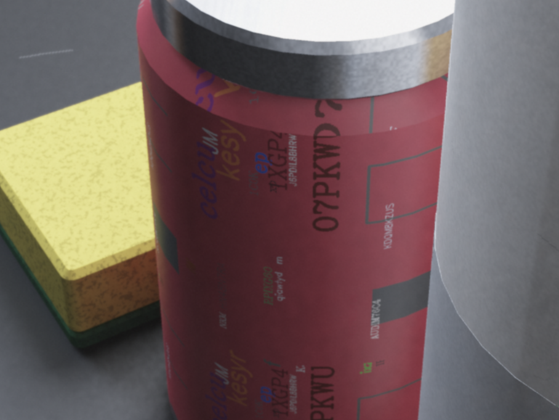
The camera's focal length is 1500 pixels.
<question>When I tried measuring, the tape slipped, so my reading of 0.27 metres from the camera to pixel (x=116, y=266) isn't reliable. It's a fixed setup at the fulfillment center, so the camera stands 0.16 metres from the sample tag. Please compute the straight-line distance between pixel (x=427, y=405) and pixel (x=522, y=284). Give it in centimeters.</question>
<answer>The distance is about 5.7 cm.</answer>
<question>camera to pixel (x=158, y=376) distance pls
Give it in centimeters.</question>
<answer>43.4 cm.</answer>
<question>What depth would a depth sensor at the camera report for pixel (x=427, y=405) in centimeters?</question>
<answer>It's about 26.6 cm away.</answer>
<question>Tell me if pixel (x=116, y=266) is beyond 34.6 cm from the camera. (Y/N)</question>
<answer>Y</answer>
